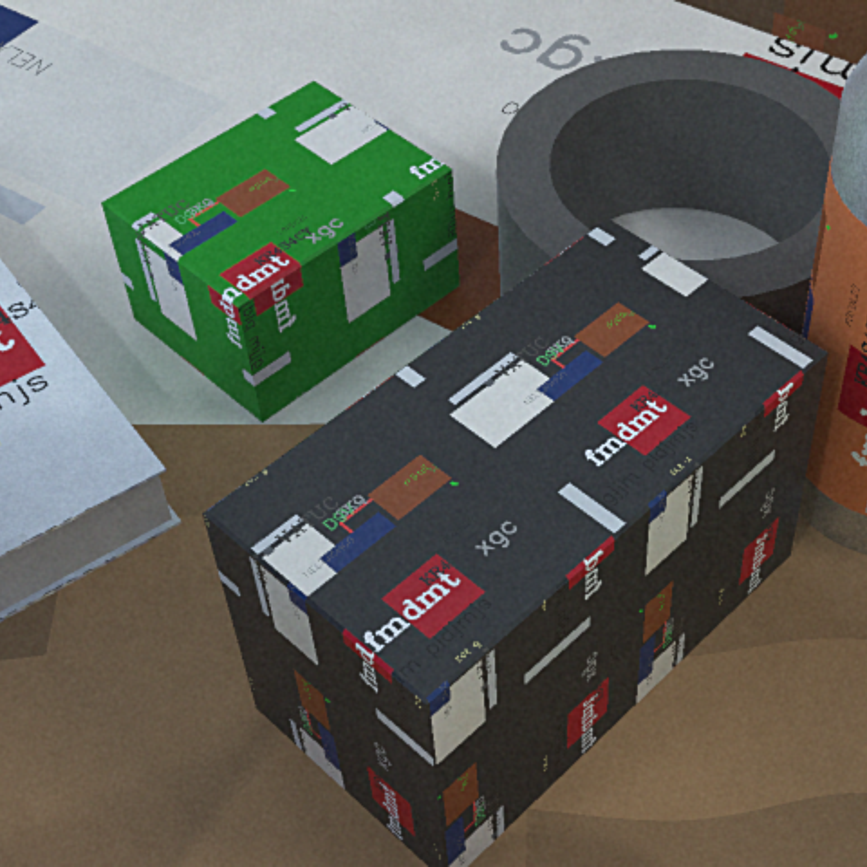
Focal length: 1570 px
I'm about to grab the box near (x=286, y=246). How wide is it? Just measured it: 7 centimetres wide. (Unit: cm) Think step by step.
Actual size ≈ 7.0 cm (your figure)
Answer: 7.0 cm
